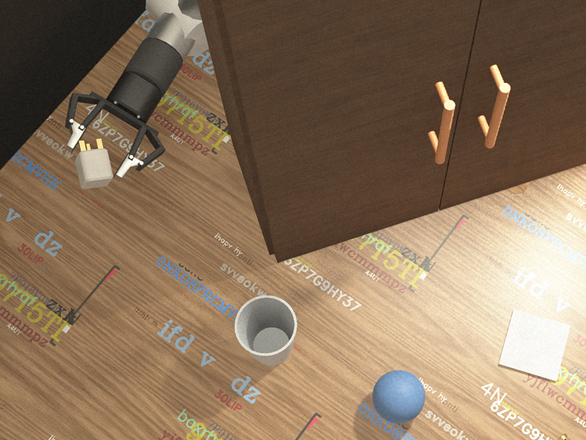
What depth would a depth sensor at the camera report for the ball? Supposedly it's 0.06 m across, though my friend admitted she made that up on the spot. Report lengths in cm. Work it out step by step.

Actual size: about 6.5 cm
Opposite edges: (372, 396), (425, 396)
Apparent size = 425 - 372 = 53 px
Focal length: about 1160 px
Distance = focal length * actual size / apparent size = 1160 * 6.5 / 53 = 142.3 cm
